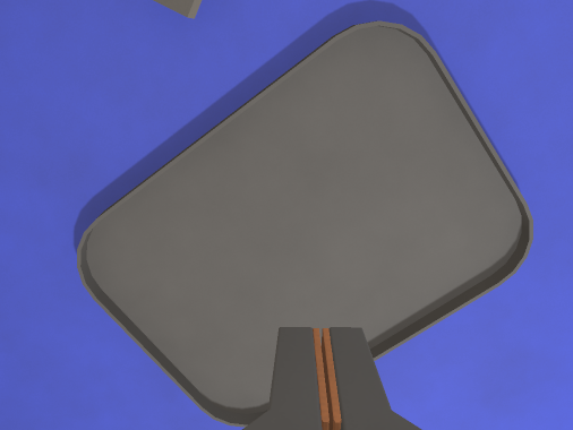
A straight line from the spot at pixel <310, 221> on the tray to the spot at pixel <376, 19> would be 10.8 cm long.
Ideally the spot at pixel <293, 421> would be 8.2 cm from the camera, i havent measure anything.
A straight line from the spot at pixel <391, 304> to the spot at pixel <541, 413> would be 13.2 cm long.
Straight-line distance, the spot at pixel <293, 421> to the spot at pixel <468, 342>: 25.9 cm.
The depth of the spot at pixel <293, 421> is 8.9 cm.
